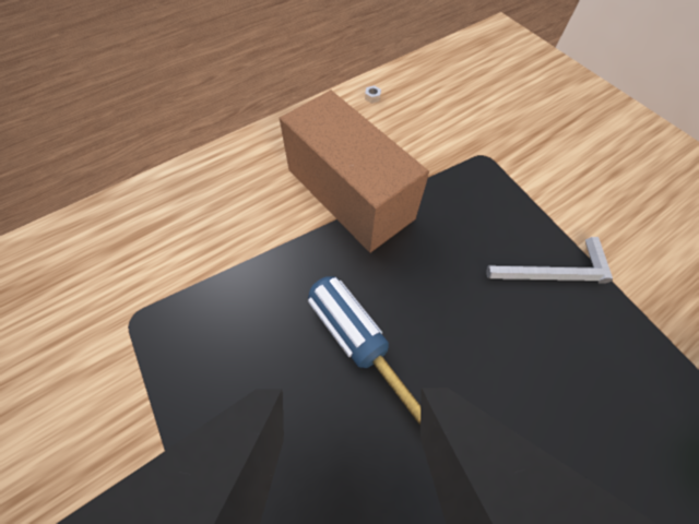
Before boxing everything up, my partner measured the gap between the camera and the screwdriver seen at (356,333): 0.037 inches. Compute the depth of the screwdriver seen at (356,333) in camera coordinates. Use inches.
It looks closer to 8.1 inches, so I'd double-check that 0.037 inches.
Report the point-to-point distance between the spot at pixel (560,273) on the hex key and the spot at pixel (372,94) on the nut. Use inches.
about 8.3 inches
